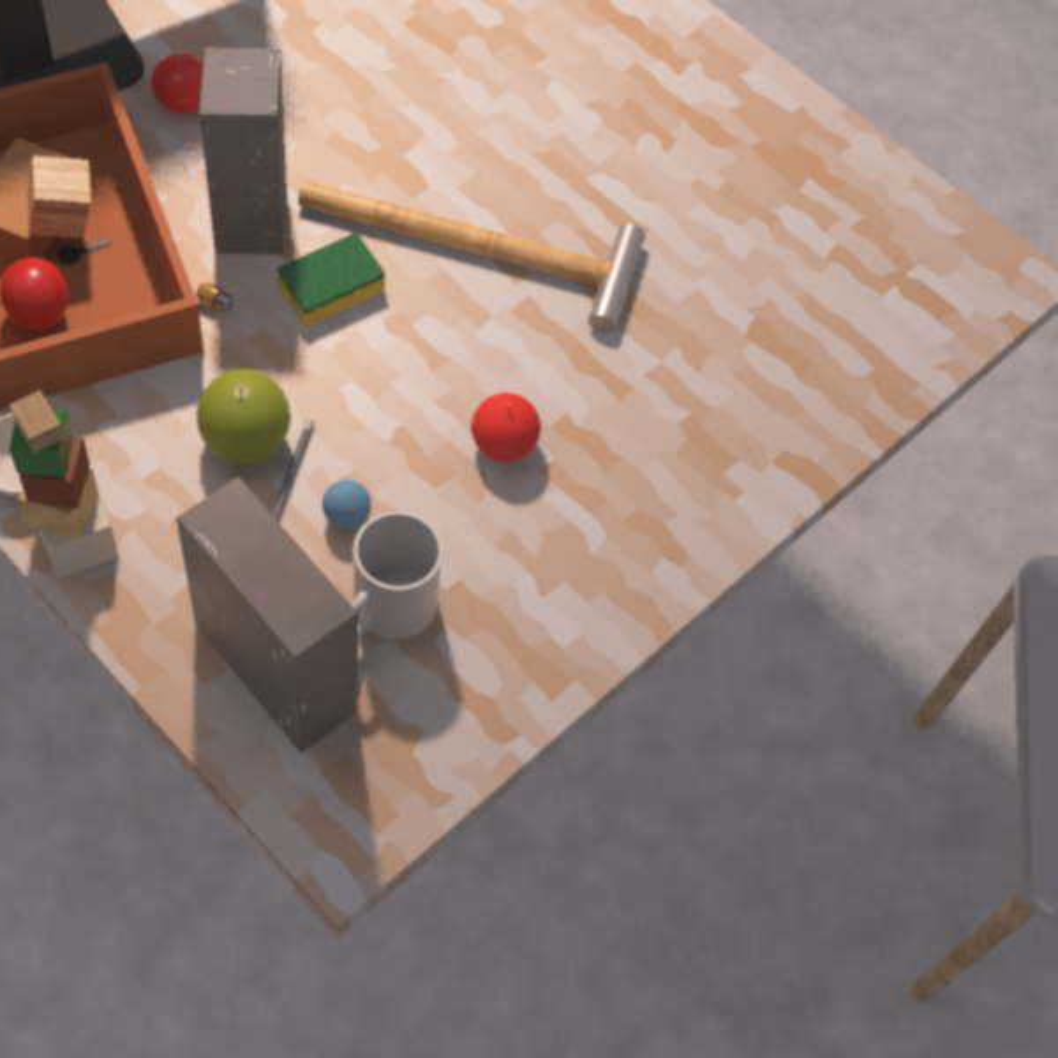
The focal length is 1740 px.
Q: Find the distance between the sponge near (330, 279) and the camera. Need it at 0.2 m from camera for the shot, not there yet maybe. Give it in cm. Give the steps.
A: Physical size ≈ 9.2 cm
Edge pixels: (287, 299), (375, 259)
Size in pixels = √((375 − 287)² + (299 − 259)²) = 97 px
Depth = focal length × physical size ÷ size in pixels = 1740 × 9.2 ÷ 97 = 165.0 cm
